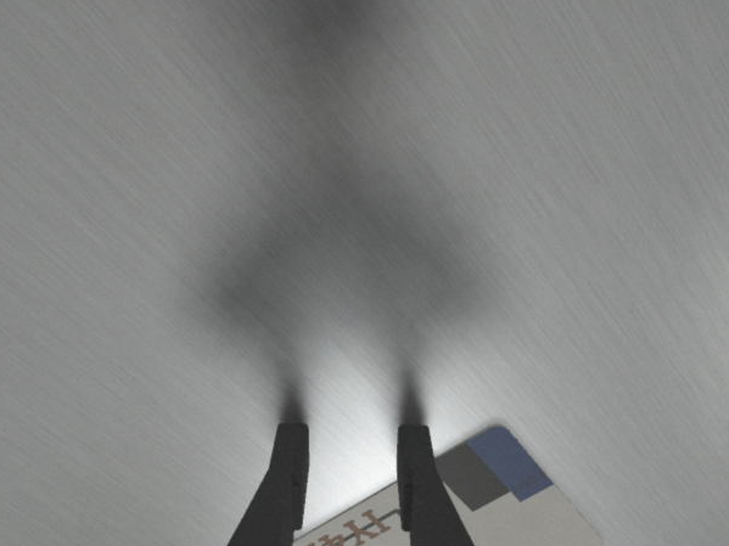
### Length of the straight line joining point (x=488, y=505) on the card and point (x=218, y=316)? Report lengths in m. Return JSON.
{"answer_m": 0.082}

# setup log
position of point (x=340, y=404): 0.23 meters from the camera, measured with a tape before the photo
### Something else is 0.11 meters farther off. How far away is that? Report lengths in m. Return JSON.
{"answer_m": 0.34}

